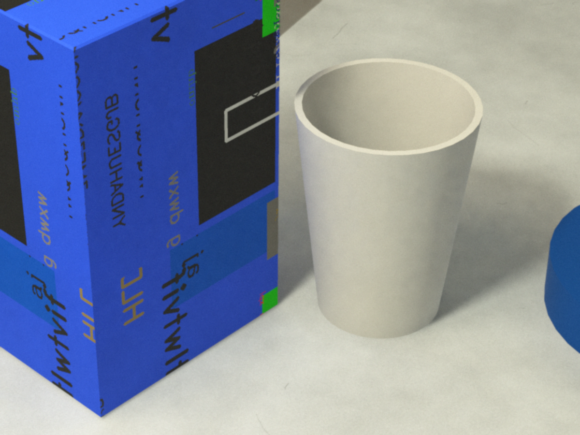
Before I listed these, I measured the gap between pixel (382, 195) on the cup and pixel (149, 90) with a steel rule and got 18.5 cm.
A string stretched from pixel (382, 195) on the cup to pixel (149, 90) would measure 18.5 cm.
